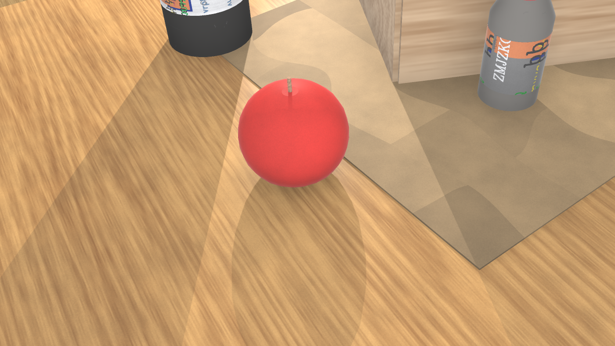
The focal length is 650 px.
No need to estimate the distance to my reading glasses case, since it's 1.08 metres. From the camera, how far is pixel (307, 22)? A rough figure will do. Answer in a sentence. Pixel (307, 22) sits about 0.6 metres away.
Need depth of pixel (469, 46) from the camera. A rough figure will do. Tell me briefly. About 0.51 metres from the camera.
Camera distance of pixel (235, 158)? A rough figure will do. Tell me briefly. Roughly 0.47 metres.
